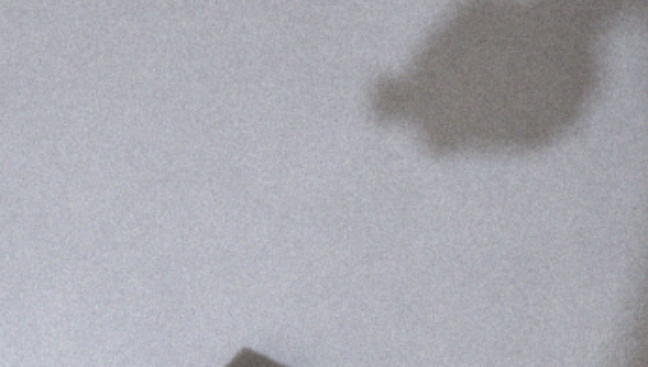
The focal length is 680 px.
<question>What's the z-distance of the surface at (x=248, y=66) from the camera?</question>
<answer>38.1 centimetres</answer>
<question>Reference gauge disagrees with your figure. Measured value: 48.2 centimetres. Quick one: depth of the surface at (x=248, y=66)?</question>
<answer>48.2 centimetres</answer>
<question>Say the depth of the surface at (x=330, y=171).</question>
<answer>48.2 centimetres</answer>
